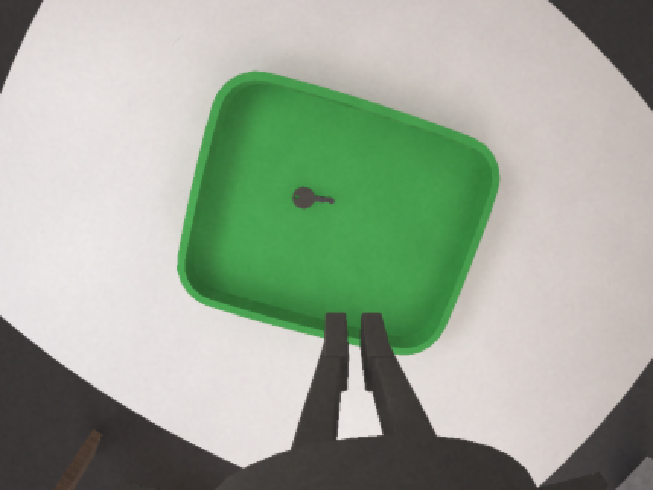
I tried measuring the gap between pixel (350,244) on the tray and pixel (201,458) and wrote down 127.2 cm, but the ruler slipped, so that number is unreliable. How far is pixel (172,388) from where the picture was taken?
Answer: 40.8 cm.
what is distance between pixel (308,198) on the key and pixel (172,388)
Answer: 26.7 cm.
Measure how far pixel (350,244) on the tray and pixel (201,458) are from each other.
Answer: 164.7 cm.
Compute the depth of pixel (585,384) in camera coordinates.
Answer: 42.5 cm.
